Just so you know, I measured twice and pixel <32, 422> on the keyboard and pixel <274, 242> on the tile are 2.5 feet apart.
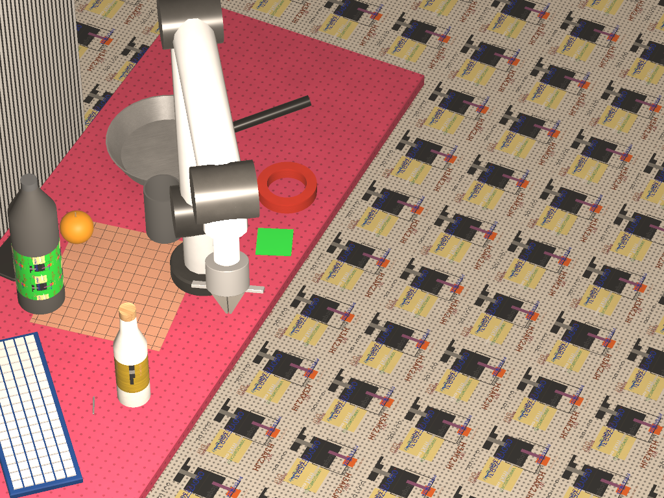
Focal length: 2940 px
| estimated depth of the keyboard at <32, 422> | 21.1 feet. |
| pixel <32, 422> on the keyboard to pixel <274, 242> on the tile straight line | 2.5 feet. |
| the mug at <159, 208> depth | 22.1 feet. |
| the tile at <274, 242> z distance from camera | 22.4 feet. |
